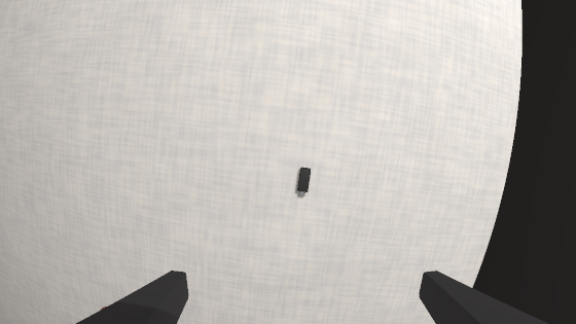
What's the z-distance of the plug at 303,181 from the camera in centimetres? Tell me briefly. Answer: The camera is 40 cm from the plug at 303,181.
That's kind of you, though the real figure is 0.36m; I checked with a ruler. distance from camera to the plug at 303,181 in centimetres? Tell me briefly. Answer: 36 cm, as you mentioned.
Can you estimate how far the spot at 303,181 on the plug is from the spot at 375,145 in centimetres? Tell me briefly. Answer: Straight line: 9.9 cm.
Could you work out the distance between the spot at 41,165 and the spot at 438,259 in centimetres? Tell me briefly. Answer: It comes to 62.8 cm.
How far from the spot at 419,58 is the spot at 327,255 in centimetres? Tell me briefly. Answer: 28.1 cm
